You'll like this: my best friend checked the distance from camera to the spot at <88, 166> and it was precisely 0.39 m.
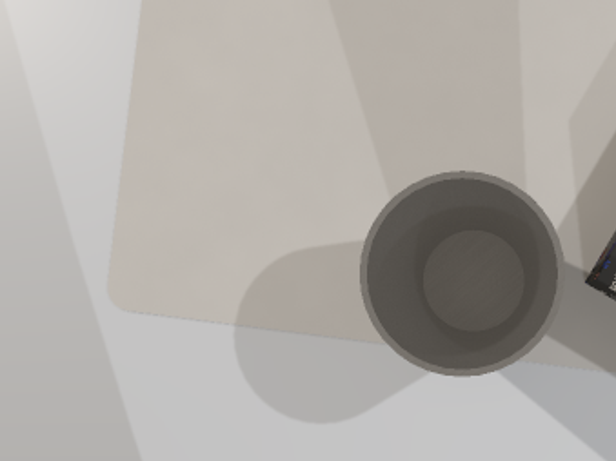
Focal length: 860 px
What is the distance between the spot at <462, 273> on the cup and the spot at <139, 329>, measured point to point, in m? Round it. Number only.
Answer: 0.14
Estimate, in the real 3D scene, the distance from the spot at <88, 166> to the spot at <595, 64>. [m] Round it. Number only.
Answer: 0.21
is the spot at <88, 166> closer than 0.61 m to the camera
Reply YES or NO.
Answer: YES.
